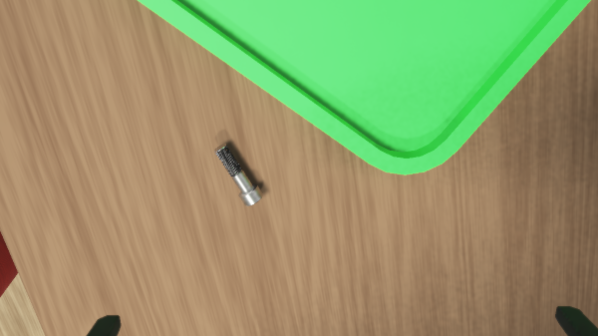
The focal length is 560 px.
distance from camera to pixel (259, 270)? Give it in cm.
26.3cm

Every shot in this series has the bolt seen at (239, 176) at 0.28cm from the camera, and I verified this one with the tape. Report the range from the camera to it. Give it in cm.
I think there's been a mix-up: it looks like 23.6cm, not 0.28cm.

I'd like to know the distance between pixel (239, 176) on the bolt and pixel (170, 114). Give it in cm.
3.8cm

